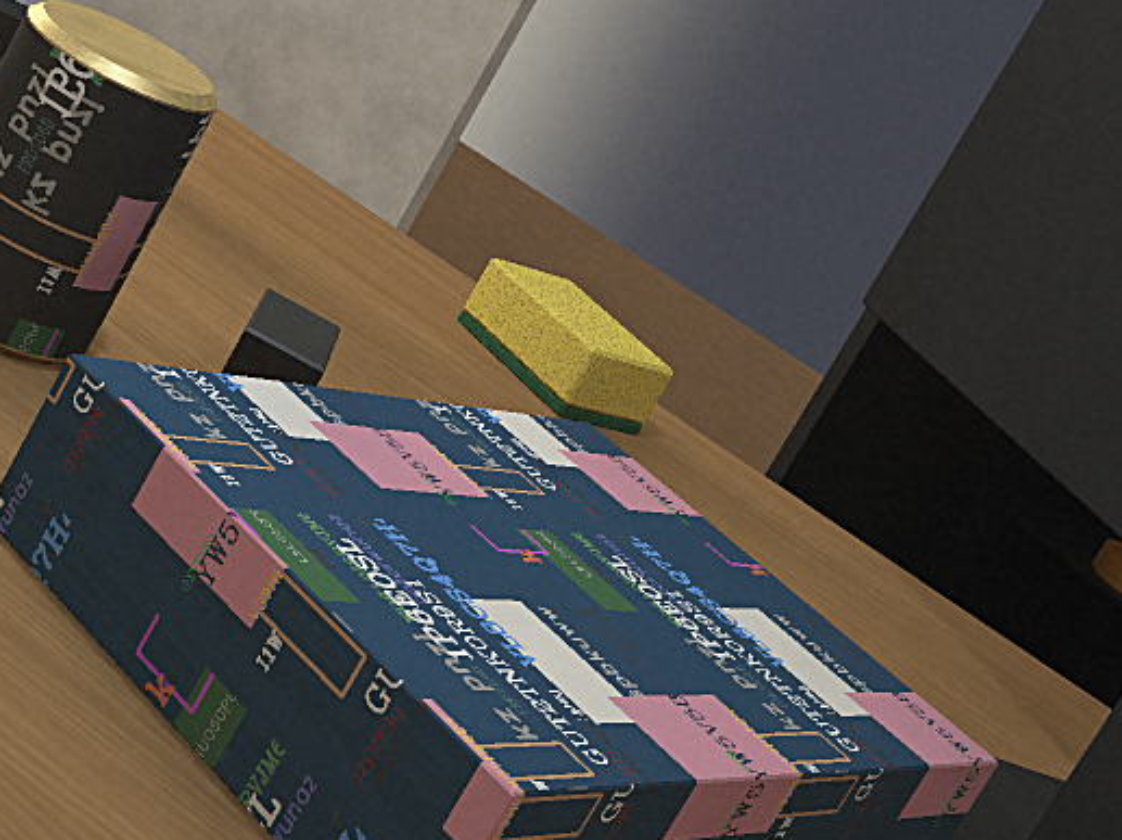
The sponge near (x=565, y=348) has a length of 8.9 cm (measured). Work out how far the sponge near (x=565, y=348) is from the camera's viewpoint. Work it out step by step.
Actual span = 8.9 cm (given)
Edges: (483, 277), (645, 418)
Span in the image = √((645 − 483)² + (418 − 277)²) = 215 px
Focal length ≈ 2480 px
Depth = focal length × actual span / span in the image = 2480 × 8.9 / 215 = 102.7 cm
